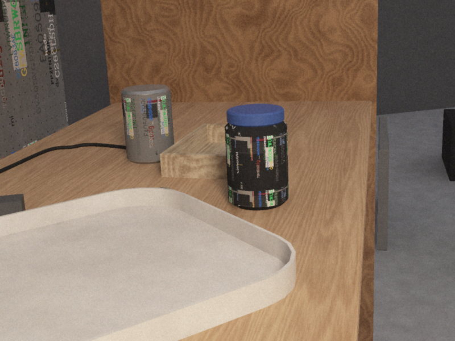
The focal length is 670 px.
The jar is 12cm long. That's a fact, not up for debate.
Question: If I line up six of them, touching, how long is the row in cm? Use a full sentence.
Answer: Going by the figure you gave, it's 72 cm.

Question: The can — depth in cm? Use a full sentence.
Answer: The camera is separated from the can by 94.3 cm.

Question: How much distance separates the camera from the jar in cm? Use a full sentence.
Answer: Along the camera's viewing axis, the jar is 72.6 cm out.

